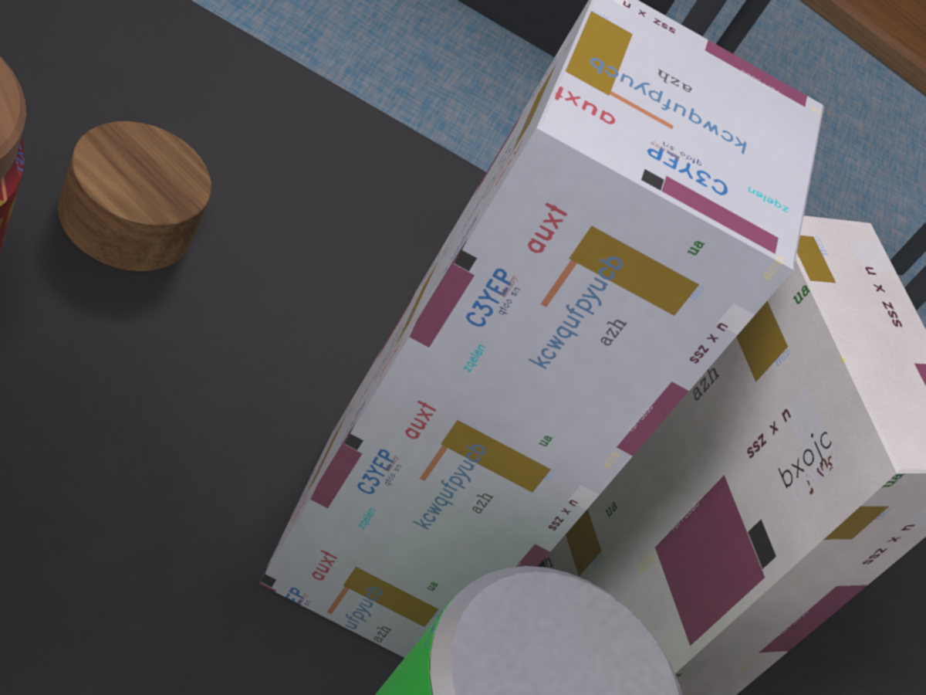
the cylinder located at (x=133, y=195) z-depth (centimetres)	54.1
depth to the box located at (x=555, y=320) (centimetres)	38
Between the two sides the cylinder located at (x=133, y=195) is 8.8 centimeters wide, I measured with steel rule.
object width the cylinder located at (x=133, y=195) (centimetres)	8.8
